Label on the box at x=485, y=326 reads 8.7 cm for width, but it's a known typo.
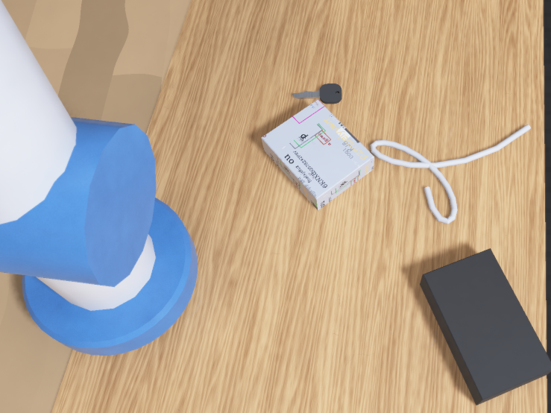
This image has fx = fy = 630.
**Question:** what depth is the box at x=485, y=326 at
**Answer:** The depth is 51.9 cm.

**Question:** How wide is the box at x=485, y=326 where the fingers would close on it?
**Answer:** Maybe 6.9 cm.

